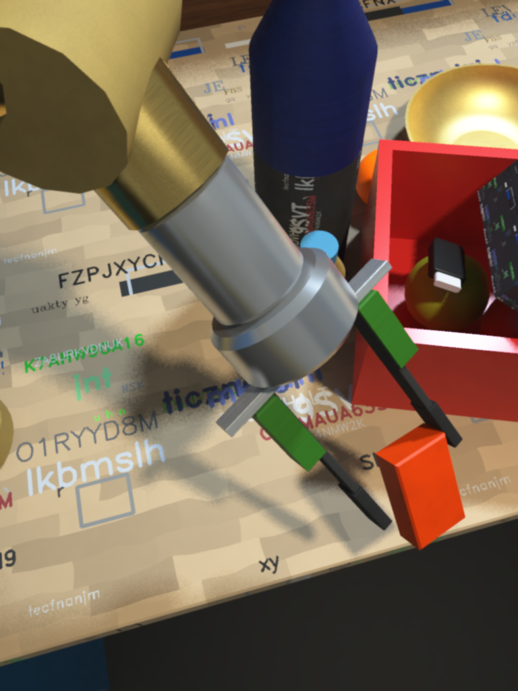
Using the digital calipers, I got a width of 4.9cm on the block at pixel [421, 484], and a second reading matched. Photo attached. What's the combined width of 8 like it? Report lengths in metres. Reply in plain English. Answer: That comes to 0.392 m.
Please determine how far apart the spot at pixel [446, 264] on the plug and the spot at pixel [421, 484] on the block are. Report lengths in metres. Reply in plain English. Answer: The distance from the spot at pixel [446, 264] on the plug to the spot at pixel [421, 484] on the block is 0.231 m.
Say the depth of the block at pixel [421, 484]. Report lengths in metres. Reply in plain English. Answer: The block at pixel [421, 484] sits 0.418 m from the camera.
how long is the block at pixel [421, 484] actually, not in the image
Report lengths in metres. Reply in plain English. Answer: Along its longest axis, the block at pixel [421, 484] measures 0.08 m.
